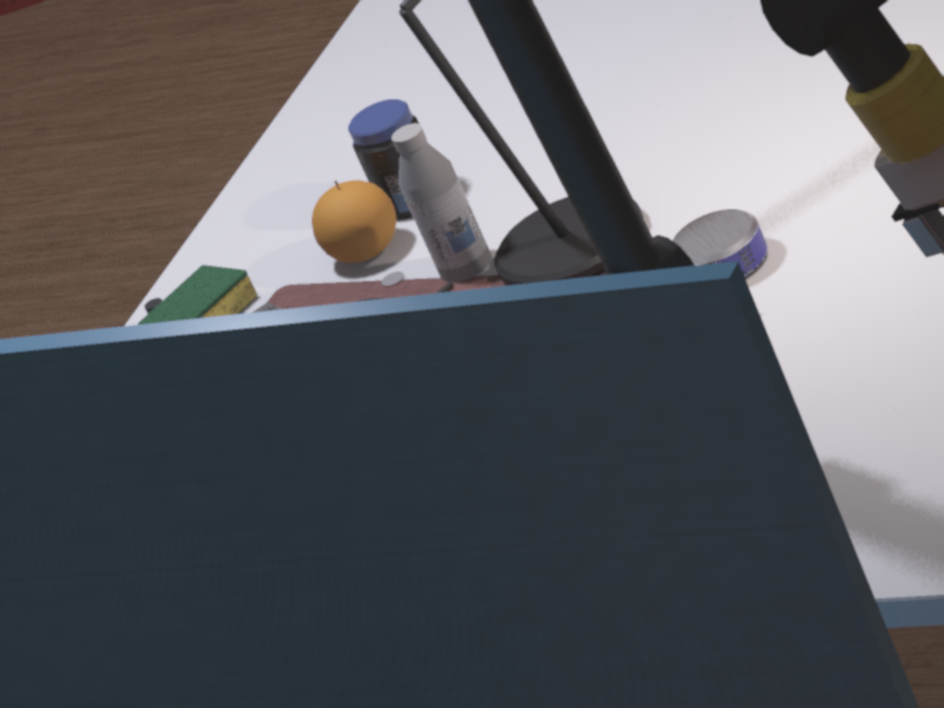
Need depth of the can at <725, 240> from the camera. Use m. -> 3.66 m
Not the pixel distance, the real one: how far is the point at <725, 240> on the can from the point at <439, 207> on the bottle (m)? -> 0.3 m
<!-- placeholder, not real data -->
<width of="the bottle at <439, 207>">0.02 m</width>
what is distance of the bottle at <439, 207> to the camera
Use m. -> 3.81 m
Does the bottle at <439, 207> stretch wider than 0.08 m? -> no
